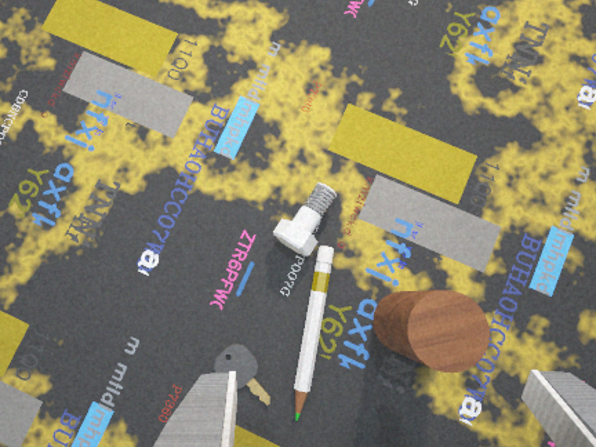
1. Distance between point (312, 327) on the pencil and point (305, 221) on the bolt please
around 7 centimeters
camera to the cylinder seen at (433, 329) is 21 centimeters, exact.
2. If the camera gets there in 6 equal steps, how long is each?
3.5 centimeters
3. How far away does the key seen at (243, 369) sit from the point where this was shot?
around 26.1 centimeters
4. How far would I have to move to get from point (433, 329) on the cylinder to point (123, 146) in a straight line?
around 23.8 centimeters
